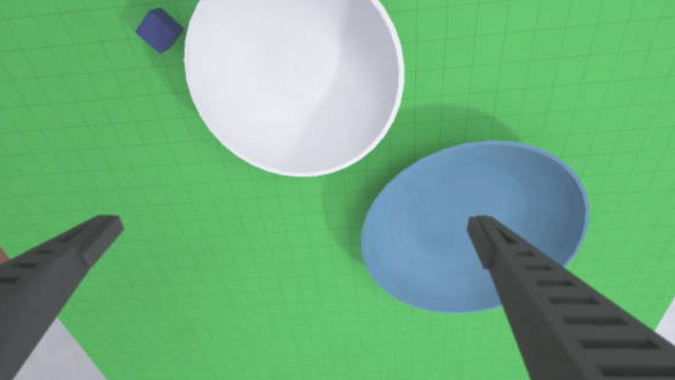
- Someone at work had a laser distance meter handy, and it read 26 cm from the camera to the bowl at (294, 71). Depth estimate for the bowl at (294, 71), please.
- 26 cm.
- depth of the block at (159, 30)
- 23 cm.
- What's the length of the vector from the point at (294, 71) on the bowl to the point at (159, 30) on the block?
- 9 cm.
